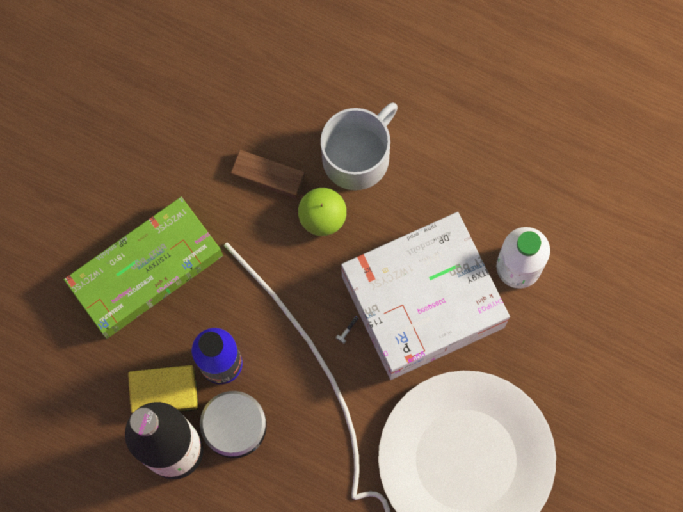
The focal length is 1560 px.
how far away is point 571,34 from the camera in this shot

217 centimeters

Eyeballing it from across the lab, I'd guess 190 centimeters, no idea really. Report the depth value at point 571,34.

217 centimeters

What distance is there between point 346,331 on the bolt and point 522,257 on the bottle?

26 centimeters

